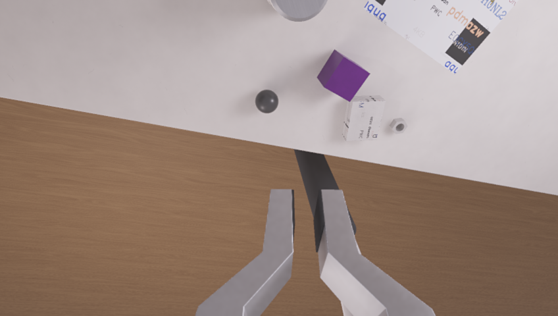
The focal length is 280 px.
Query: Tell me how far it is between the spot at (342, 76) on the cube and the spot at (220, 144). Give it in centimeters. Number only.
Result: 108.1
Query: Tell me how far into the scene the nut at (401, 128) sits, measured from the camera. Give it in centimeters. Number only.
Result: 52.8
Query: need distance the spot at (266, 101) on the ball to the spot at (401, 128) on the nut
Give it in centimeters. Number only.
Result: 26.8
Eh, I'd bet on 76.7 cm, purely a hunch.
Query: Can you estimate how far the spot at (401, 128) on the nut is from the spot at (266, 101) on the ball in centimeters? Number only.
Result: 26.8
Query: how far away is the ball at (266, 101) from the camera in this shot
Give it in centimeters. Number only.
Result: 44
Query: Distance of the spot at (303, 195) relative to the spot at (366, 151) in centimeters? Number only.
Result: 113.2
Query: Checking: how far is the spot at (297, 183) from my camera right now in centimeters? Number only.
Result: 161.1
